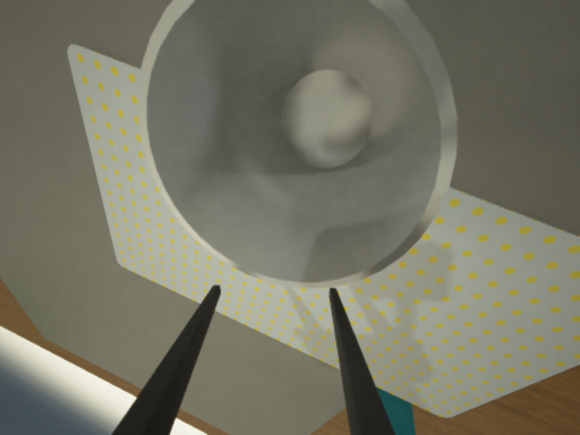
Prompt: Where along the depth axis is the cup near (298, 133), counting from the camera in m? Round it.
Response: Depth: 0.15 metres.

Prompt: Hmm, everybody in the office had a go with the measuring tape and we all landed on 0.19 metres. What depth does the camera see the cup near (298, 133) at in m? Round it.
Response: Depth: 0.19 metres.

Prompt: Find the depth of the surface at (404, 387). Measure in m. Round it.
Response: It's 0.34 metres away.

